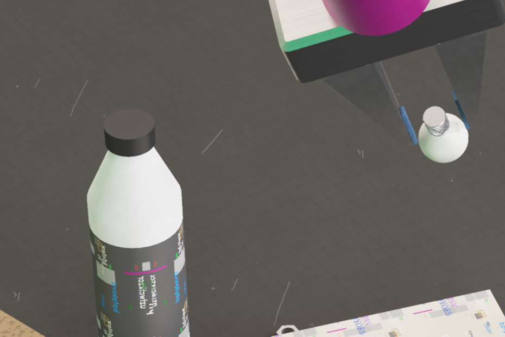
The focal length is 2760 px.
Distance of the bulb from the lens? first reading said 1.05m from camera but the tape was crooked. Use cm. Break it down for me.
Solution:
True size: about 2.5 cm
Edges: (421, 126), (465, 148)
Apparent size = sqrt((465 - 421)^2 + (148 - 126)^2) = 49 px
Distance from the camera = focal length * true size / apparent size = 2760 * 2.5 / 49 = 140.8 cm
